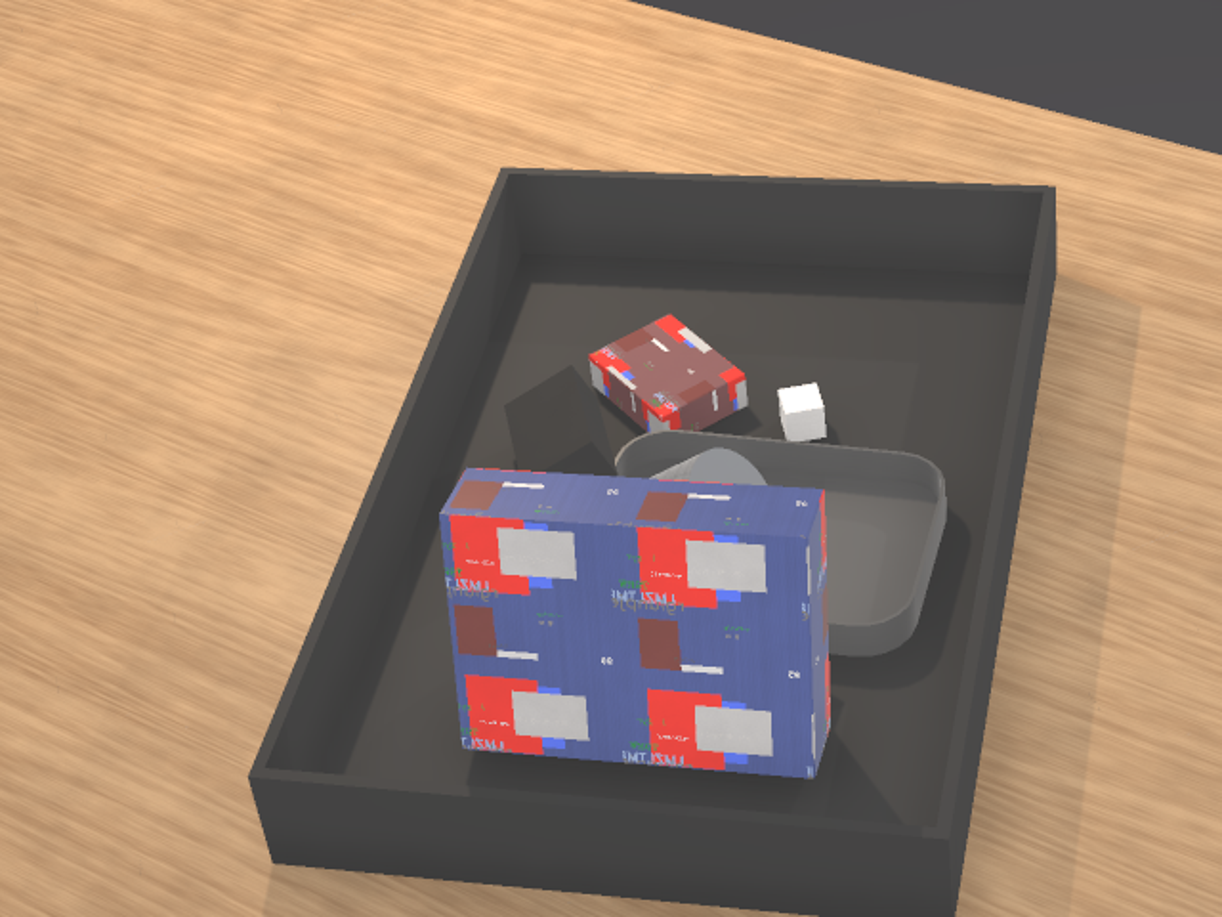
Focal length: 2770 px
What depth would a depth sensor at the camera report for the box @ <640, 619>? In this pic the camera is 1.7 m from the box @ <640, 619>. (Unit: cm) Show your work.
Distance = 170.0 cm (given)
Answer: 170.0 cm
